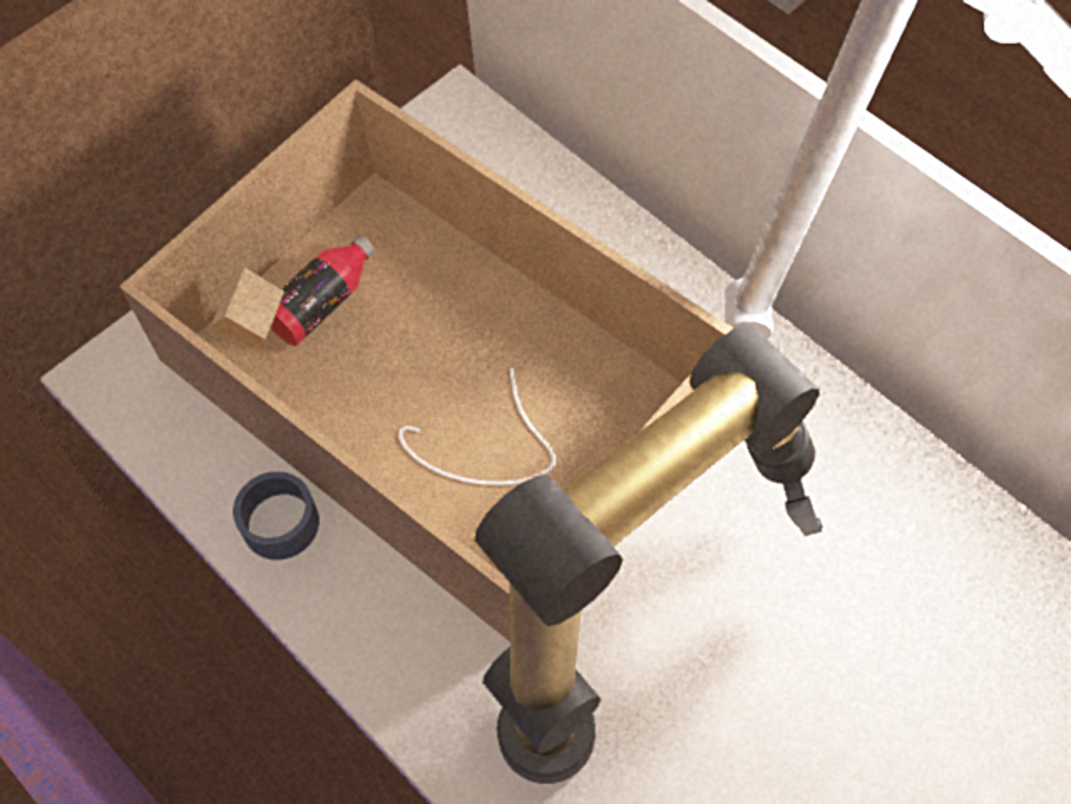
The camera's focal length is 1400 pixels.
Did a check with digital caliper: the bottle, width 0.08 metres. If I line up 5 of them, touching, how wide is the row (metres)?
0.4
